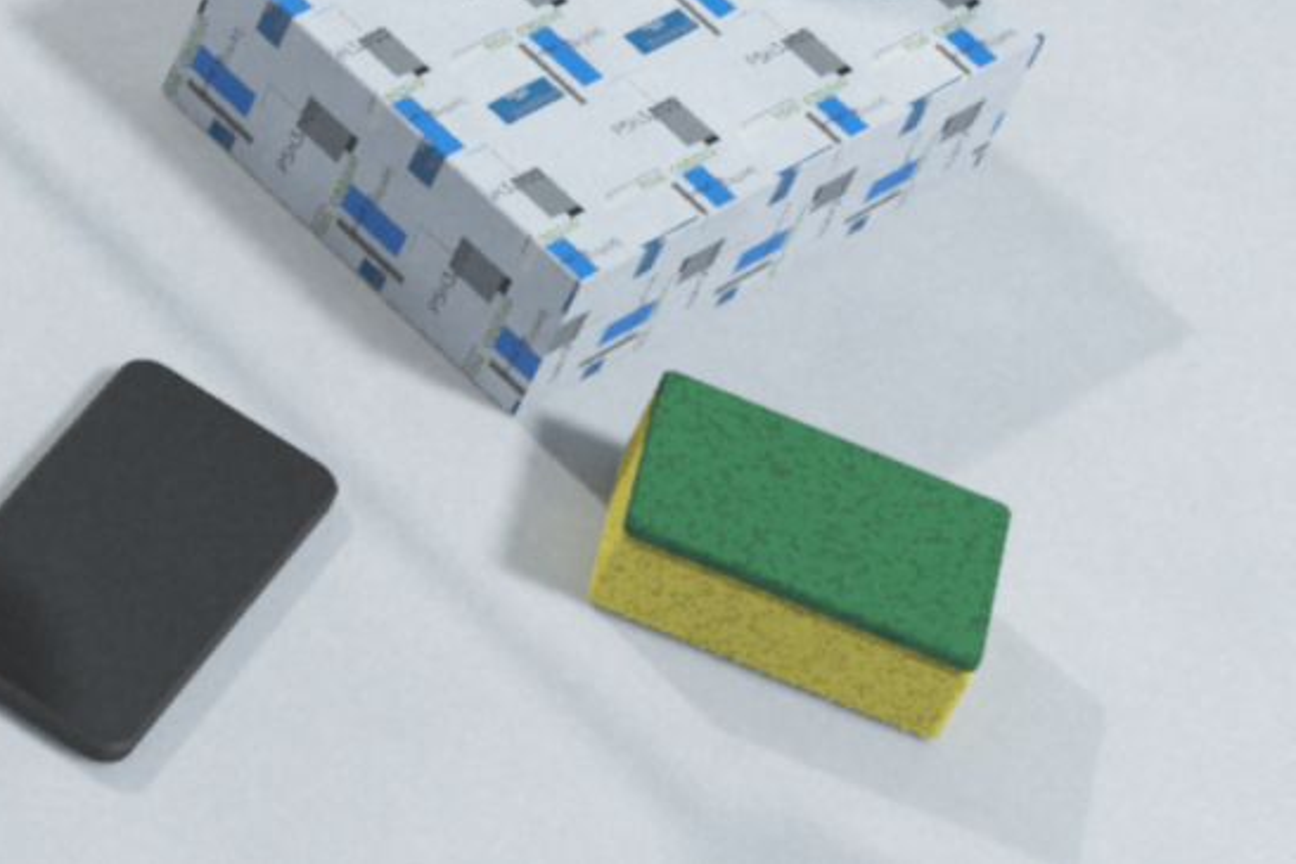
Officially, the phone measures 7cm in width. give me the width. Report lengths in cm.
7cm

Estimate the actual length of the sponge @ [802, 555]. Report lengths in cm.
about 11cm

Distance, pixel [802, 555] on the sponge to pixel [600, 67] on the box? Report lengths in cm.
about 17cm

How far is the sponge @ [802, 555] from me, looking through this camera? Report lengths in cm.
about 262cm

